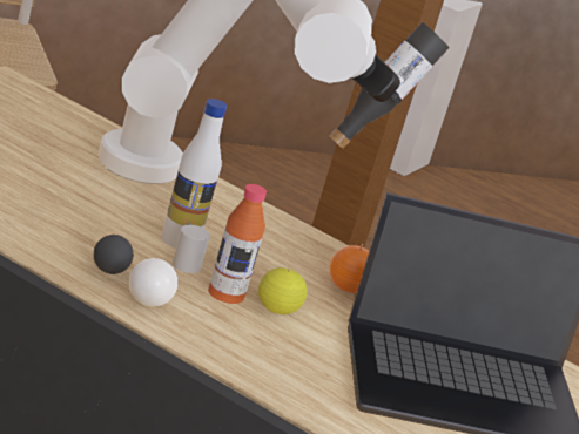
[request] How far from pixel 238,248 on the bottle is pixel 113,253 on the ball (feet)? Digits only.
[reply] 0.6
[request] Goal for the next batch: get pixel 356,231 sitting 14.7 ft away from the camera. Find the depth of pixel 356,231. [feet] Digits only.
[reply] 13.4
